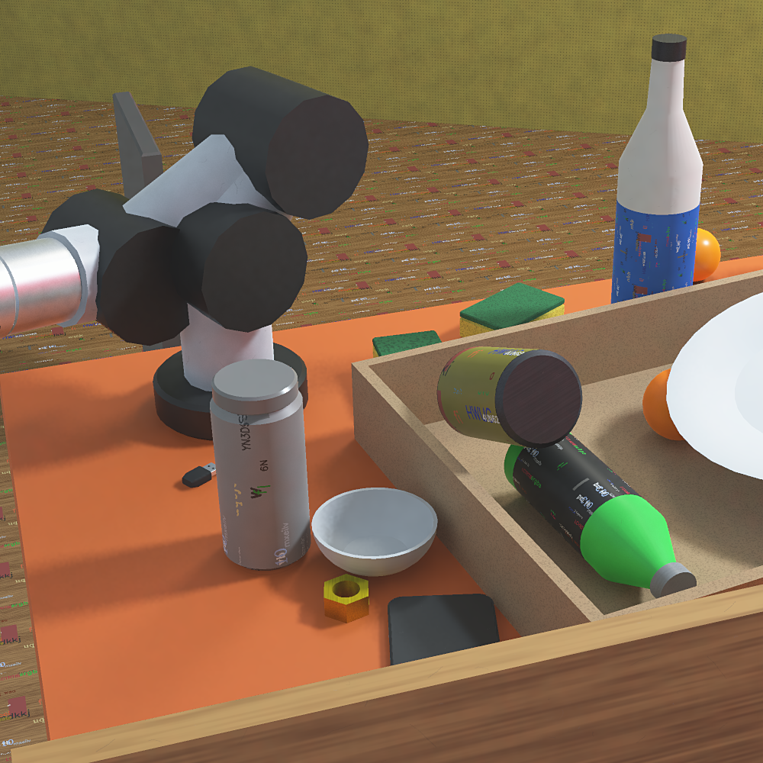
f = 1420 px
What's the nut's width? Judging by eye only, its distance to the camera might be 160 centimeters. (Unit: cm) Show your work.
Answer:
Distance ≈ 101.7 cm
Endpoints: (324, 599), (368, 597)
Apparent size = √((368 − 324)² + (599 − 597)²) = 44 px
Real size = distance × apparent size / focal length = 101.7 × 44 / 1420 = 3.2 cm
